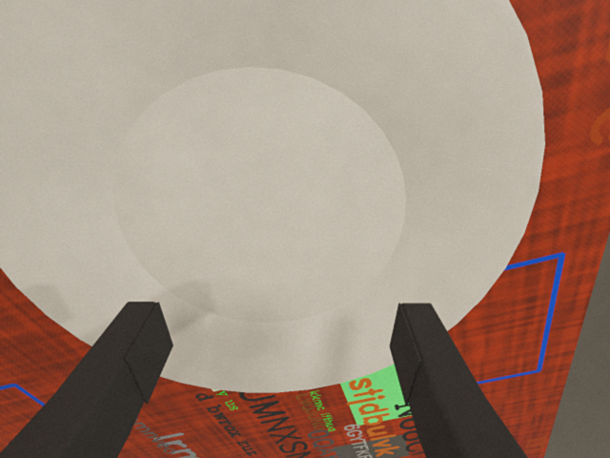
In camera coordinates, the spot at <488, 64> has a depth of 9.2 centimeters.
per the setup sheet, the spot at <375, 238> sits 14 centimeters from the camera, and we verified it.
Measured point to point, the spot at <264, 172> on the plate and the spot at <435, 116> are 6.5 centimeters apart.
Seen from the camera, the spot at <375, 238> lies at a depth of 14 centimeters.
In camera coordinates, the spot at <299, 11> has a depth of 8.9 centimeters.
